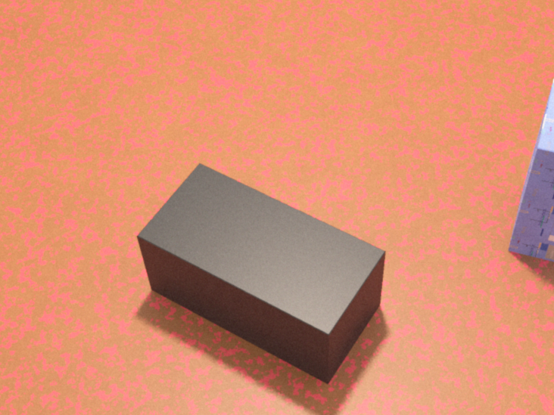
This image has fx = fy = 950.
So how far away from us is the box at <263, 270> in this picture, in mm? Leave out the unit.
865
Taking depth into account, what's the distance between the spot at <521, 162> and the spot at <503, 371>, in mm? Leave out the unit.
266
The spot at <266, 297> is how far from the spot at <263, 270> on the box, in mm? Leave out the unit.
29
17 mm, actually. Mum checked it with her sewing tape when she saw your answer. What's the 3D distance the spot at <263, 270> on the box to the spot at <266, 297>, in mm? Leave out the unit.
17
